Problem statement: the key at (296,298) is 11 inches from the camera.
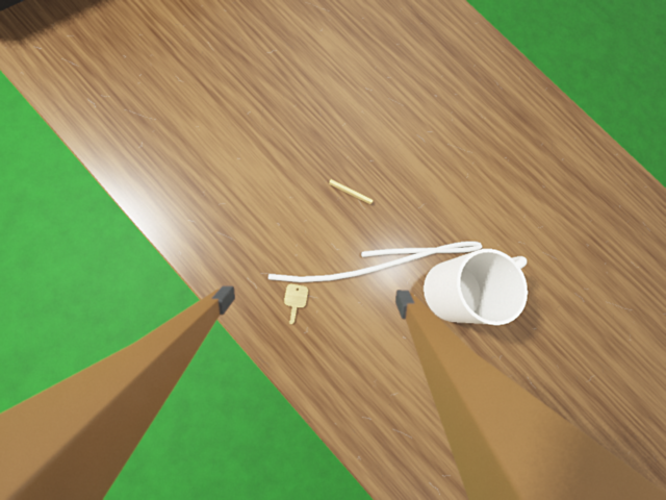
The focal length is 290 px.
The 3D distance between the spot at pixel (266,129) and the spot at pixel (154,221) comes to 5.9 inches.
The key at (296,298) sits 11 inches from the camera.
